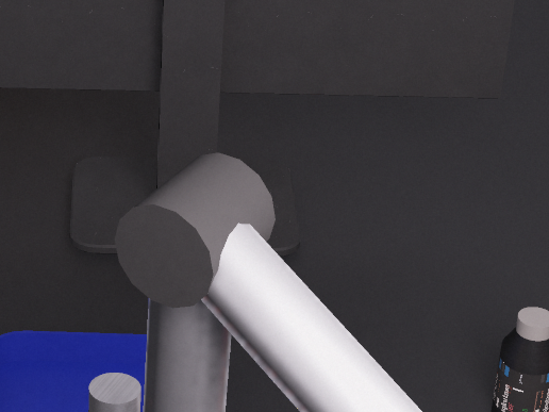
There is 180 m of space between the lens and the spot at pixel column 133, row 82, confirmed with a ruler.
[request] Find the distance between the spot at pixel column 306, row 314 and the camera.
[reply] 87.8 cm
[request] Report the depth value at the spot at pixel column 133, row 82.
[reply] 180 m can't be right. It looks like about 176.1 cm.
